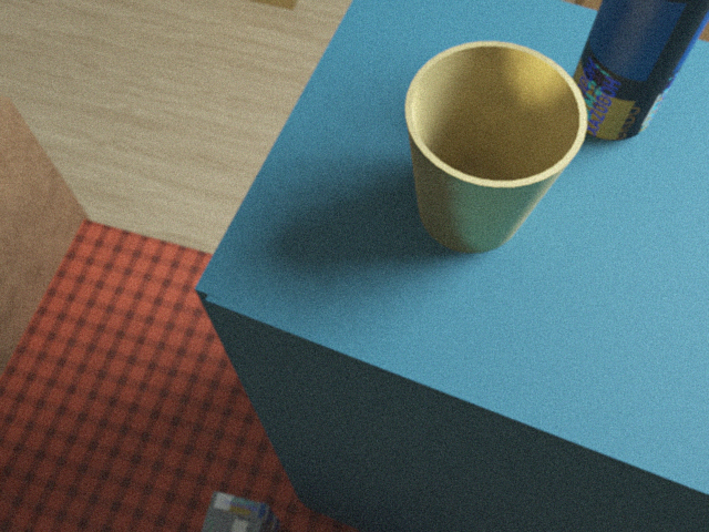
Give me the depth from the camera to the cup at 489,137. about 16.3 inches
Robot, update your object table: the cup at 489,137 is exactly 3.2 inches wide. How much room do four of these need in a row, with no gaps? 12.8 inches
